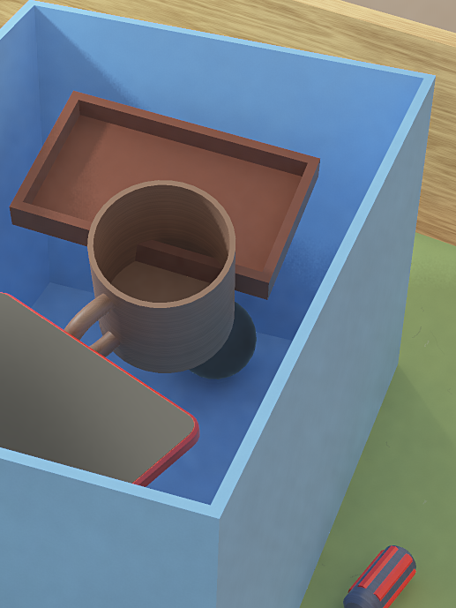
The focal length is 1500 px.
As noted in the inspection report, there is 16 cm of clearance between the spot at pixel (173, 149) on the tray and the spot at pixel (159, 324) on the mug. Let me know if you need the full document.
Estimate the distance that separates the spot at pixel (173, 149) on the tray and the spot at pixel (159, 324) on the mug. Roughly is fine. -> 16 cm
